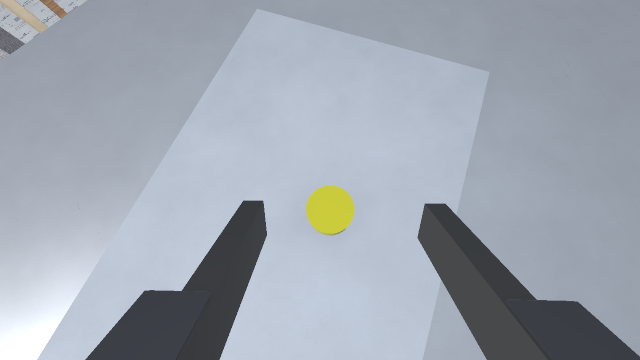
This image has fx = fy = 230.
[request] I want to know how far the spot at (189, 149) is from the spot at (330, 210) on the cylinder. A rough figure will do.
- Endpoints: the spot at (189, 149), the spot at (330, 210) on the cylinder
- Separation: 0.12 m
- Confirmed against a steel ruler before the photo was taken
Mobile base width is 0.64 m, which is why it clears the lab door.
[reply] 0.12 m
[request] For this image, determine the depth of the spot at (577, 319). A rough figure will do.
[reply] 0.06 m
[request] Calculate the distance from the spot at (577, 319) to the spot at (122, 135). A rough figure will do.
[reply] 0.26 m
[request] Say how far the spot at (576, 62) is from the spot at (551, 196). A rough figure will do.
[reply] 0.12 m
